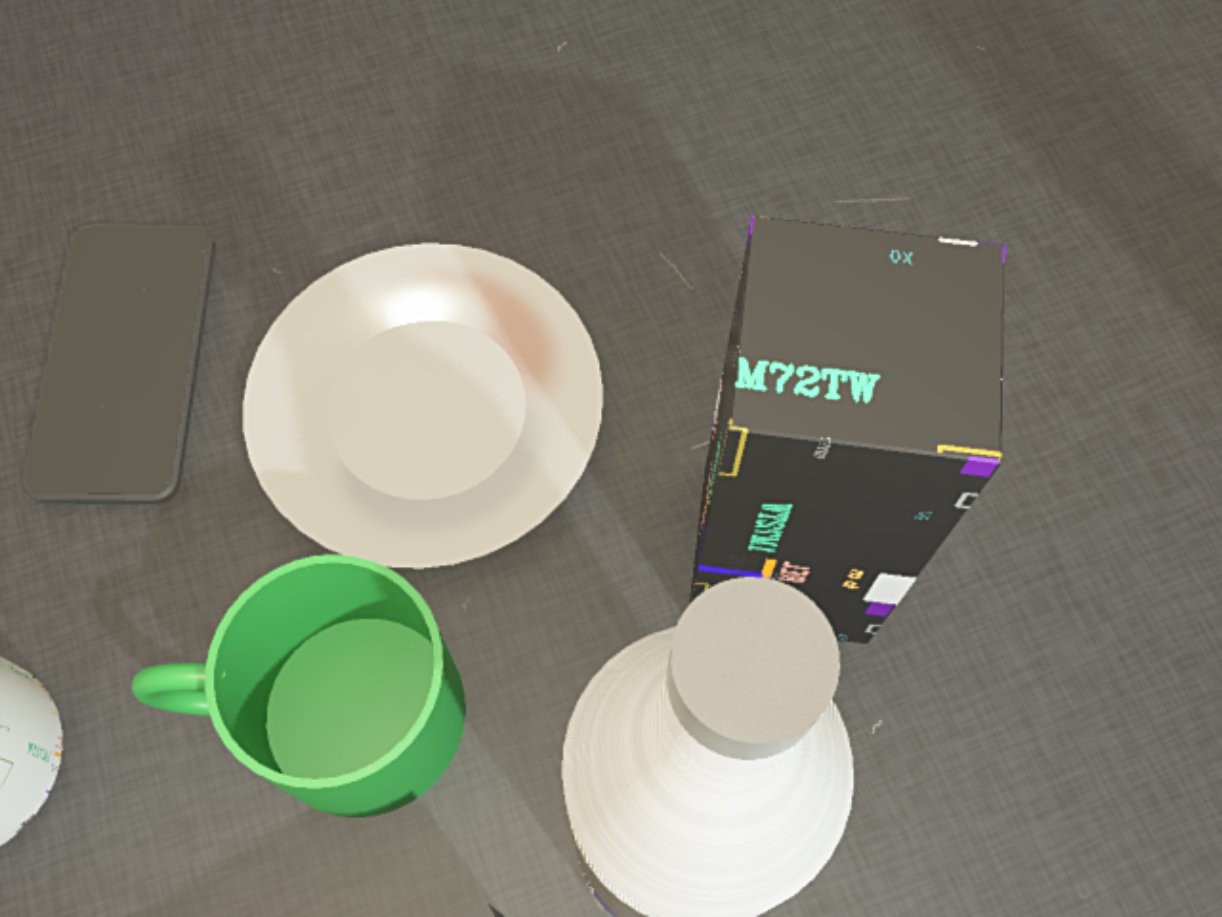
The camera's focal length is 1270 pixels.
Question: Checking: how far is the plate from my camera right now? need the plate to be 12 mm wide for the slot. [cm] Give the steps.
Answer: Physical size: about 15.8 cm
Endpoints: (243, 405), (600, 405)
Apparent size = 600 - 243 = 357 px
Distance = focal length * physical size / apparent size = 1270 * 15.8 / 357 = 56.2 cm
